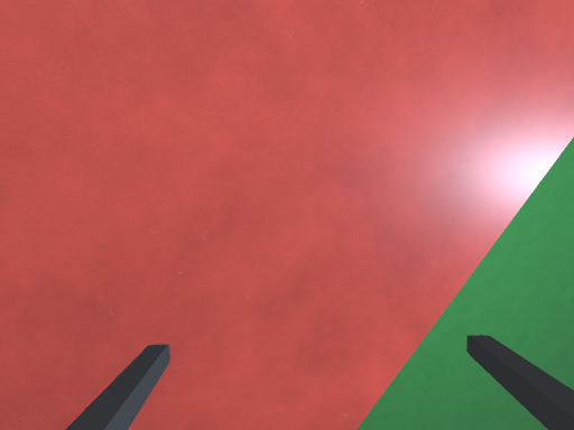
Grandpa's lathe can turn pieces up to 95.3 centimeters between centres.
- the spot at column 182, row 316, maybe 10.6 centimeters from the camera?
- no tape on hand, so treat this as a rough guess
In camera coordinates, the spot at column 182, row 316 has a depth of 19.9 centimeters.
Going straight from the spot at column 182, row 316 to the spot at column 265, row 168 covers 10.3 centimeters.
